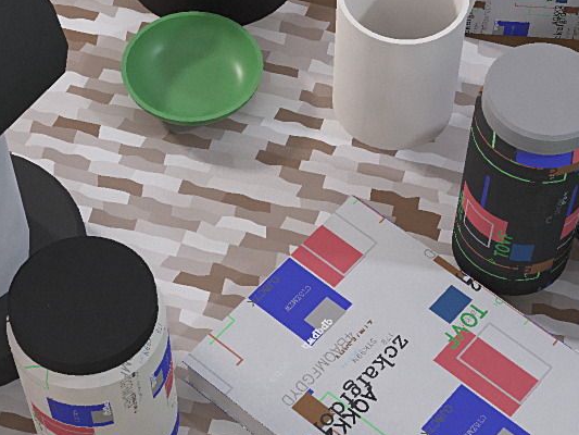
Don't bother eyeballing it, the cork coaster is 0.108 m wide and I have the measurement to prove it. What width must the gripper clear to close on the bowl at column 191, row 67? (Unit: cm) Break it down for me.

Distance ~ 88.7 cm
Opposite edges: (121, 68), (262, 68)
Size in pixels = 262 - 121 = 141 px
Focal length ~ 1490 px
Actual size = distance * size in pixels / focal length = 88.7 * 141 / 1490 = 8.4 cm
